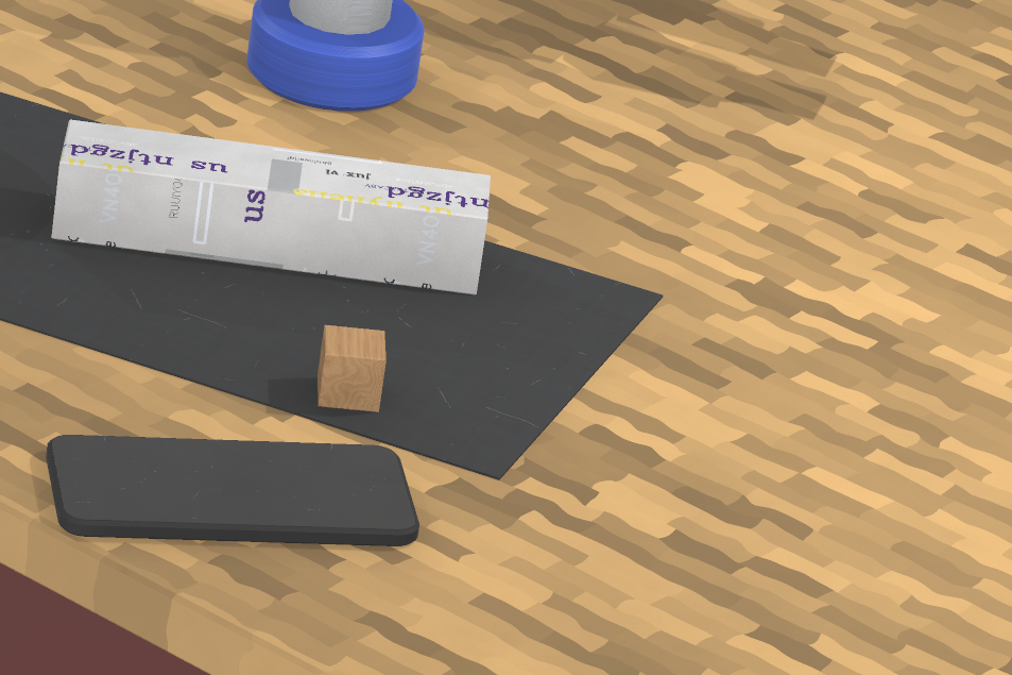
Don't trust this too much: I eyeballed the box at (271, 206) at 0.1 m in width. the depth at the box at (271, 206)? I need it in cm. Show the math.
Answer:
Actual size ≈ 5.7 cm
Opposite edges: (263, 265), (279, 147)
Size in pixels = sqrt((279 - 263)^2 + (265 - 147)^2) = 119 px
Focal length ≈ 5690 px
Distance from the camera = focal length * actual size / size in pixels = 5690 * 5.7 / 119 = 272.5 cm
